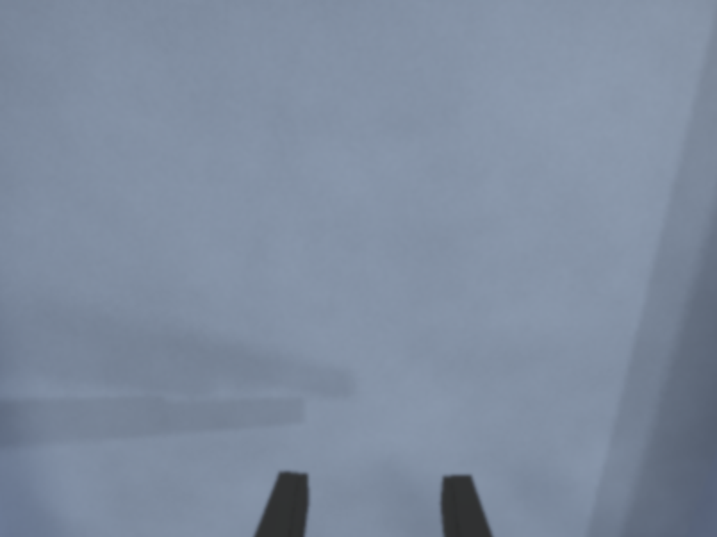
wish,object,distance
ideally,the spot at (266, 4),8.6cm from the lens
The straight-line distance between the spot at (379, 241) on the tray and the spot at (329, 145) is 2.3cm.
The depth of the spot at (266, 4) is 10.8cm.
